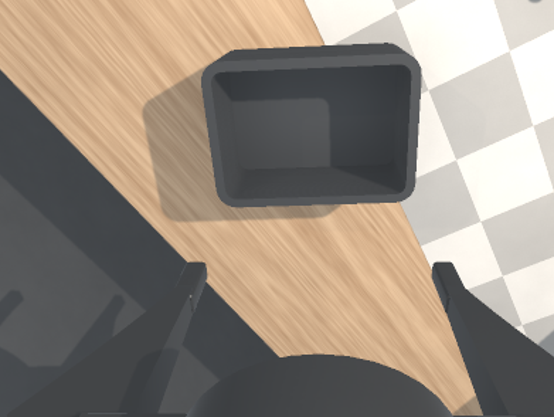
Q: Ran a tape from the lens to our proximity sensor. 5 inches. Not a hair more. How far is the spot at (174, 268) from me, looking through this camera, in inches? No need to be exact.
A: 27 inches.
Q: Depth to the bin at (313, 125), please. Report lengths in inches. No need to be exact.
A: 12 inches.
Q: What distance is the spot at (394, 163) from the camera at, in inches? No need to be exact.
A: 12 inches.
